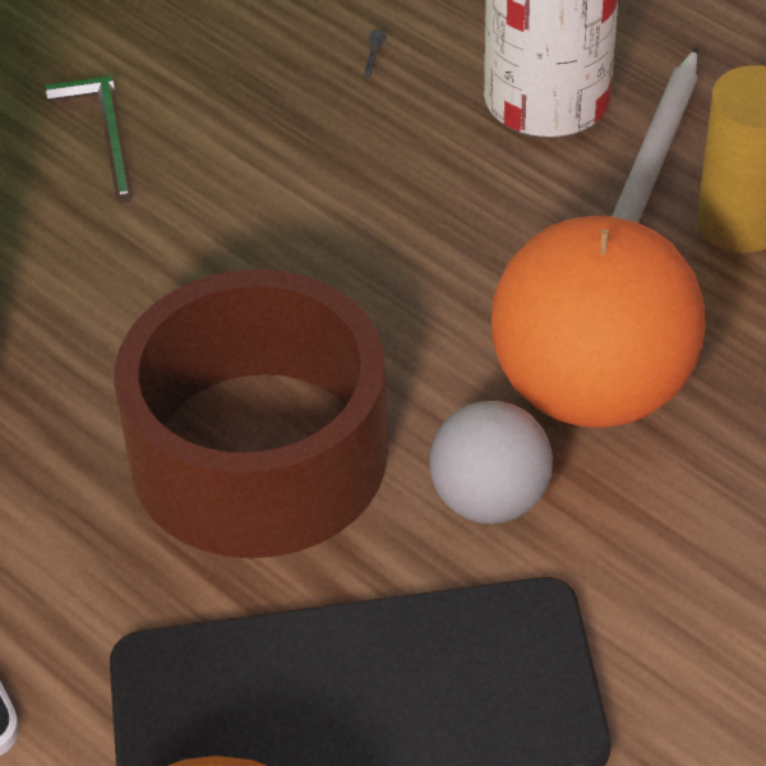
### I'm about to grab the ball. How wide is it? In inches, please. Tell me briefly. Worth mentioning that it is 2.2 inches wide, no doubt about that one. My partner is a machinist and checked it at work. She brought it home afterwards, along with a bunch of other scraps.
2.2 inches wide.

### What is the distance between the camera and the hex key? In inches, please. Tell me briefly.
The camera is 45.6 inches from the hex key.

